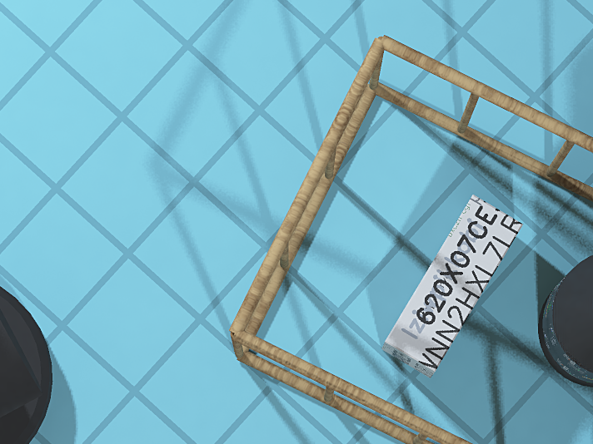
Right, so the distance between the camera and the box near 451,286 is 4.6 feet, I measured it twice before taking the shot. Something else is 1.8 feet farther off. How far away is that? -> 6.4 feet.
